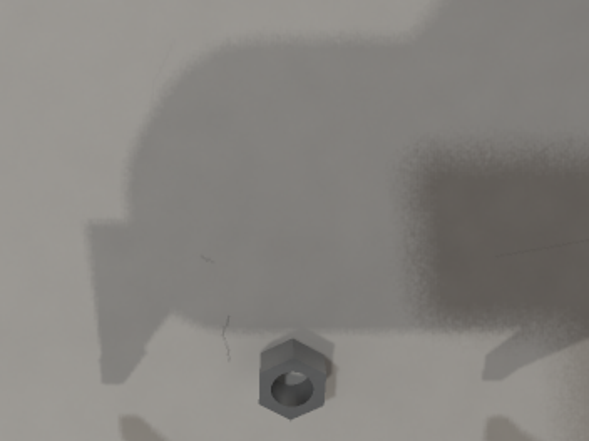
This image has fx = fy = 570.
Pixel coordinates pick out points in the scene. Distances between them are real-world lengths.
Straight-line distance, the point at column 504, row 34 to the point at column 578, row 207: 4 cm.
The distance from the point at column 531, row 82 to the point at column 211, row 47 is 7 cm.
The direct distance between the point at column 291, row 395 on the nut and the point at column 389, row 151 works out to 7 cm.
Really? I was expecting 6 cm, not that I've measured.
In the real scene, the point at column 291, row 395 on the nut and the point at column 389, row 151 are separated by 7 cm, point to point.
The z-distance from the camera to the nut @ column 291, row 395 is 15 cm.
